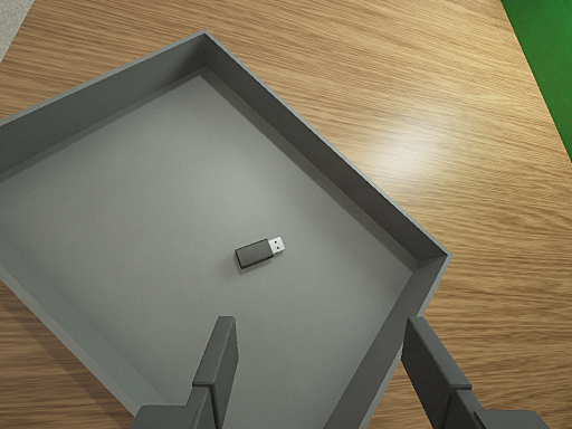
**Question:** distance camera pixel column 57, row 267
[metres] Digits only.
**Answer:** 0.181

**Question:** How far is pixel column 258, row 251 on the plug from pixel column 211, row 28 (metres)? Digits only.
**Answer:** 0.271

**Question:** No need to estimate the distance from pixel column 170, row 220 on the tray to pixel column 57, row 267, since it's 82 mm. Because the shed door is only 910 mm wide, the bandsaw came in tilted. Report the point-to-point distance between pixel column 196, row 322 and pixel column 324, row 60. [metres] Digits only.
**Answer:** 0.344

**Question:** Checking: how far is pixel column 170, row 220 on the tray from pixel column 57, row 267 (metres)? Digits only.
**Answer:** 0.082

